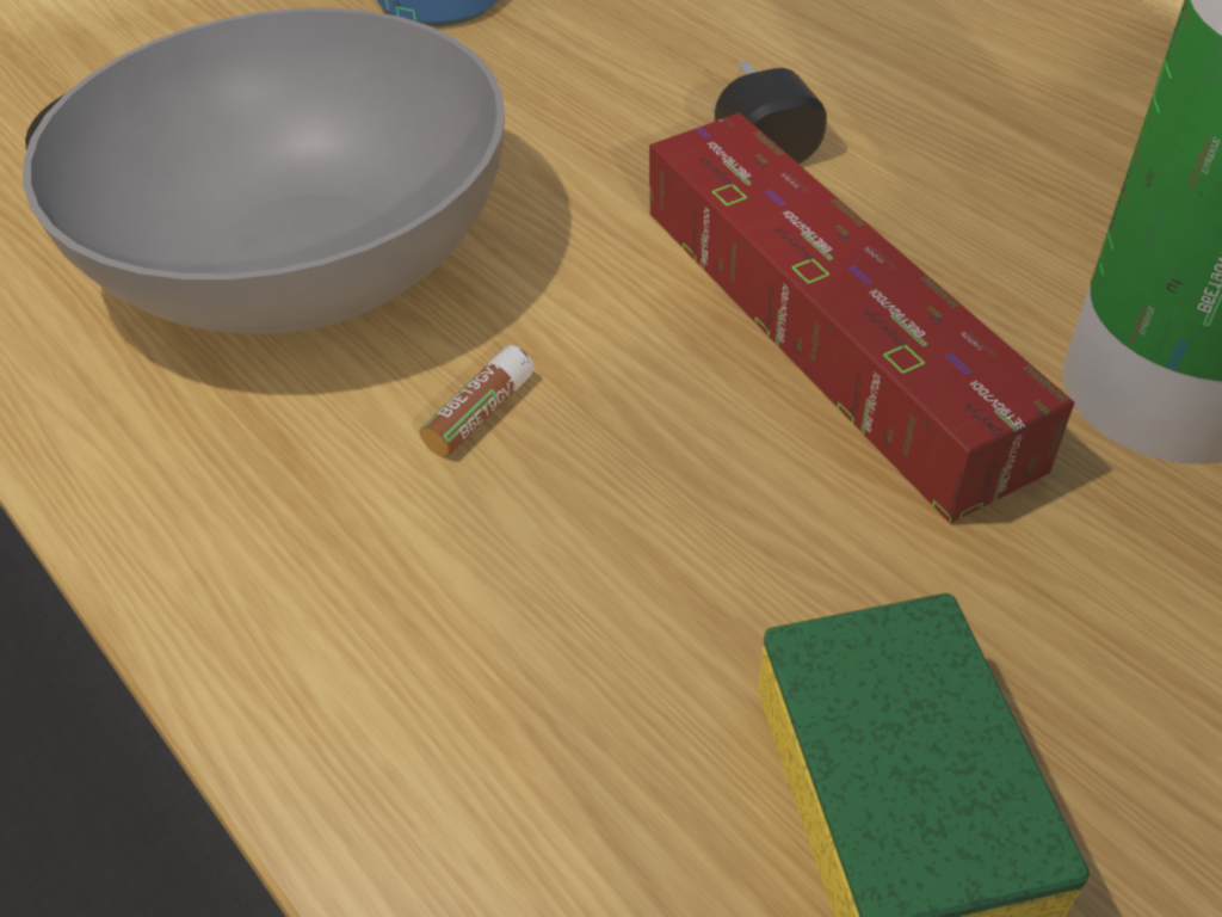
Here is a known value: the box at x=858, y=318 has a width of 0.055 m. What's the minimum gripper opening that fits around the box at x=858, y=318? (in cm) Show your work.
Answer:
True size ≈ 5.5 cm (from the question)
Answer: 5.5 cm
